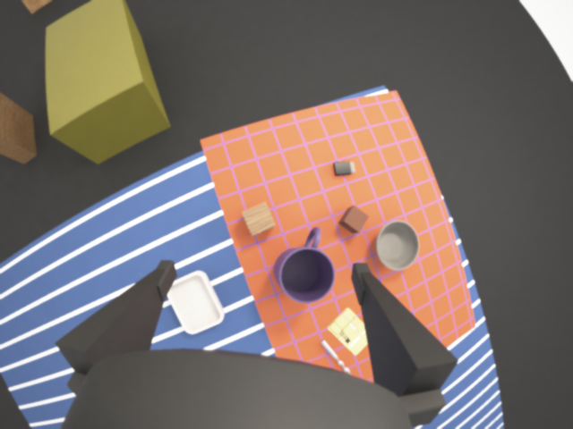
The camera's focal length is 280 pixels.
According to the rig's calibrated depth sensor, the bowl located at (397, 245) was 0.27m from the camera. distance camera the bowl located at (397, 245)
Depth: 0.27m.

